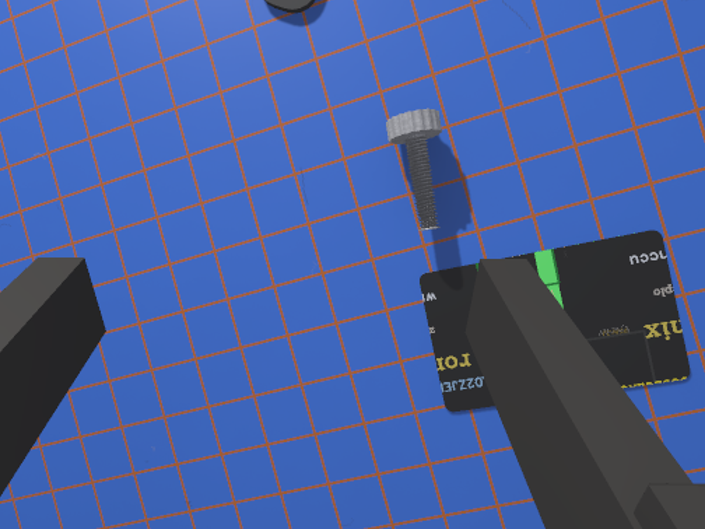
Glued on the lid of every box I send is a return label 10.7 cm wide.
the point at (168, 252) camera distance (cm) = 18.8
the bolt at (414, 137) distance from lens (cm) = 16.4
